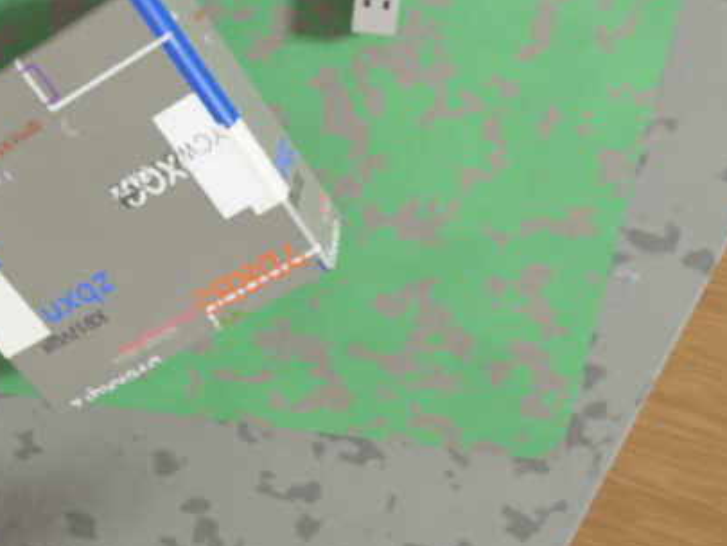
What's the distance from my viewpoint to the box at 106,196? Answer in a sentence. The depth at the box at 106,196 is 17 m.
Roughly 16.7 cm. The 17 m figure must have the wrong number or unit.
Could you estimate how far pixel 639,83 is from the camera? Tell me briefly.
About 18.1 cm.
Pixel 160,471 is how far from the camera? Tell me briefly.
23 cm, roughly.
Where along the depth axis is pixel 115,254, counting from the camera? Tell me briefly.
Estimated at 17.2 cm.
